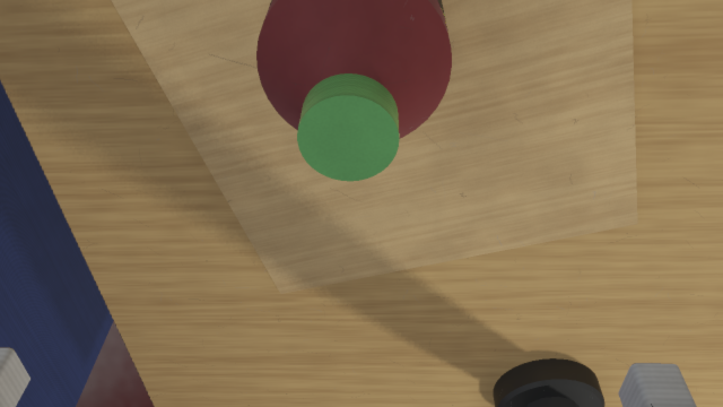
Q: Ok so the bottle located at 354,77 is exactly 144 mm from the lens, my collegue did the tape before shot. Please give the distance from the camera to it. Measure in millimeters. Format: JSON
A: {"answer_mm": 144}
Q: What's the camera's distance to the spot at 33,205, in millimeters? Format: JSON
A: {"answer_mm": 723}
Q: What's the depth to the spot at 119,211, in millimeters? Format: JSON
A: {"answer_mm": 334}
